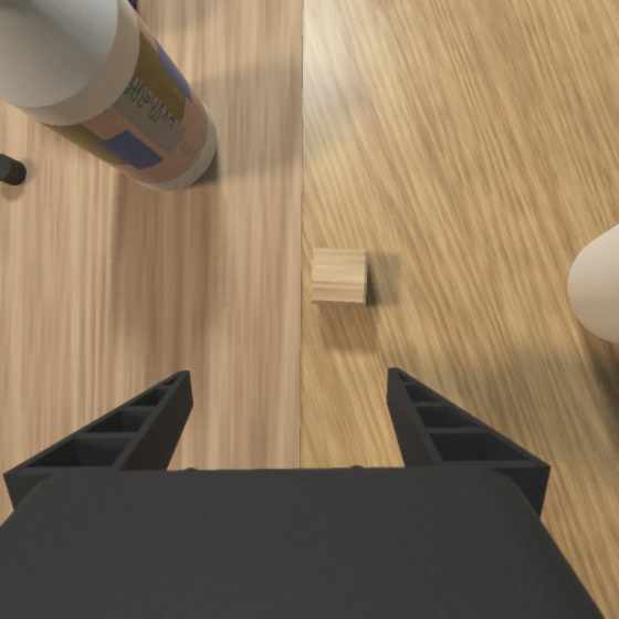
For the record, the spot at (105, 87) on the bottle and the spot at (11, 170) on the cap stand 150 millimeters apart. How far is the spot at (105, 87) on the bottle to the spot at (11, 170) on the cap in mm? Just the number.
150
